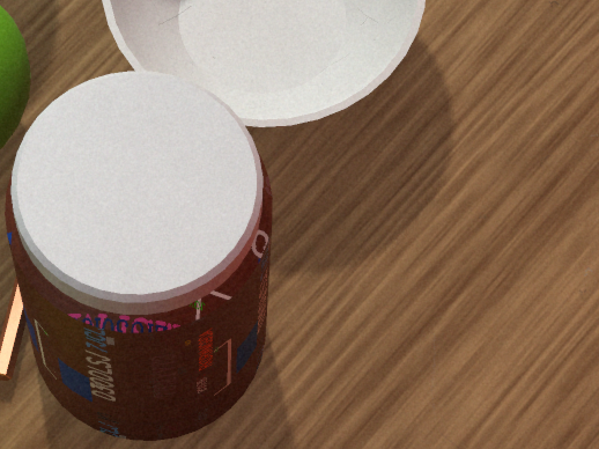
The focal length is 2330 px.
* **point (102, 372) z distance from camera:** 771mm
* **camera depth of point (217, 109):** 737mm
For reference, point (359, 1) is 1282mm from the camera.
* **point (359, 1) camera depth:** 1282mm
